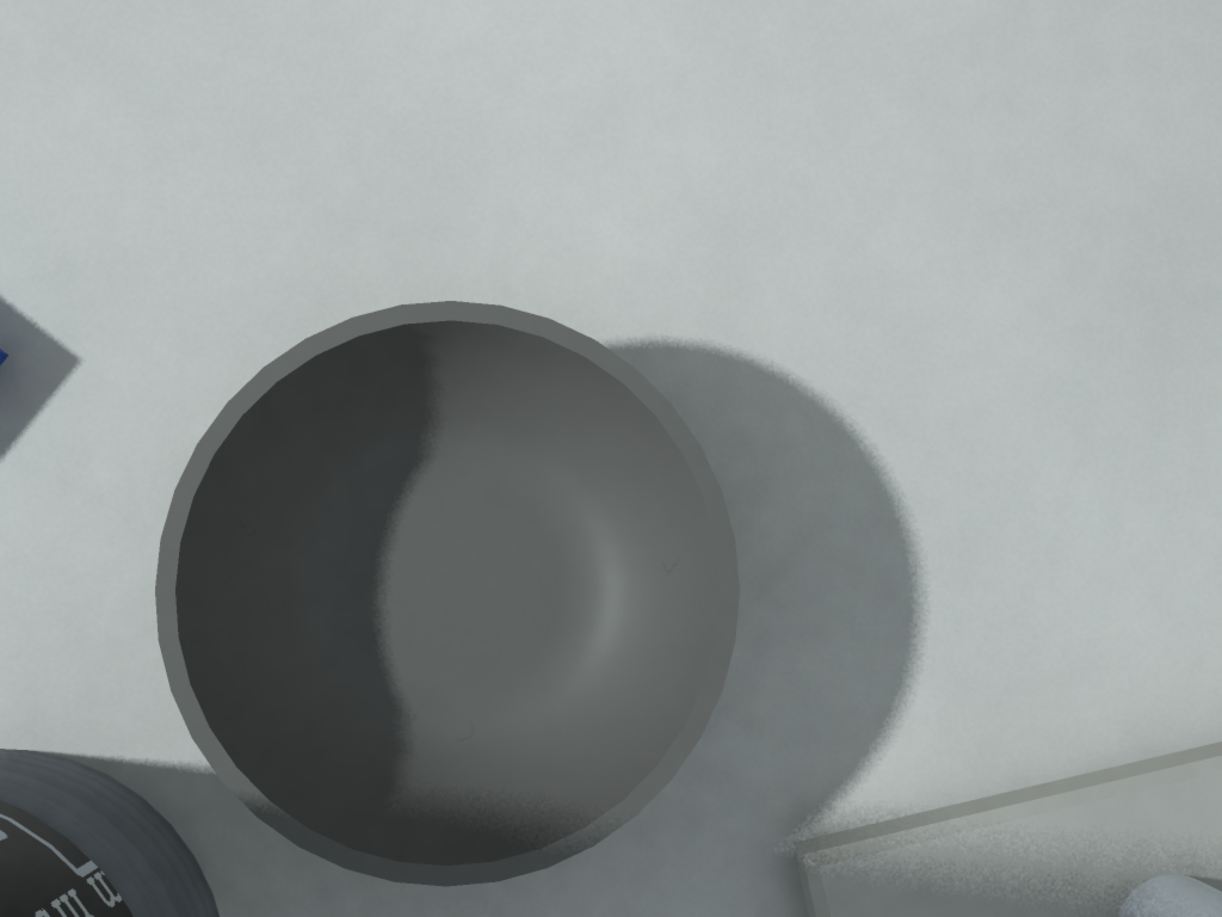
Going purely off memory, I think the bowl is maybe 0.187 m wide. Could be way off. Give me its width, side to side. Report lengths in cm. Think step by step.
Depth ≈ 23.9 cm
Edges: (240, 800), (653, 386)
Apparent span = √((653 - 240)² + (800 - 386)²) = 585 px
Focal length ≈ 1600 px
Real span = depth · apparent span / focal length = 23.9 · 585 / 1600 = 8.7 cm
